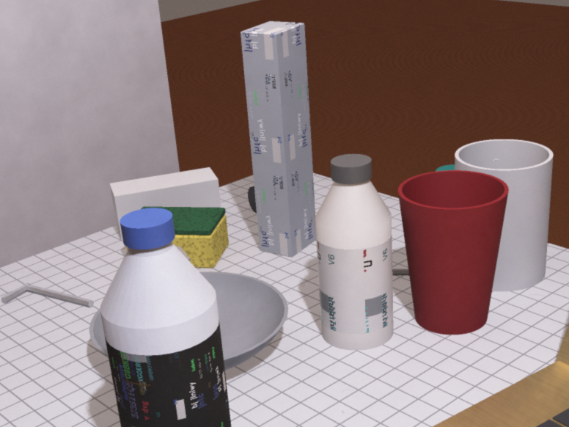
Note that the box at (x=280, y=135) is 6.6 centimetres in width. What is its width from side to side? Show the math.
Physical size = 6.6 cm (given)
So the width is 6.6 cm.
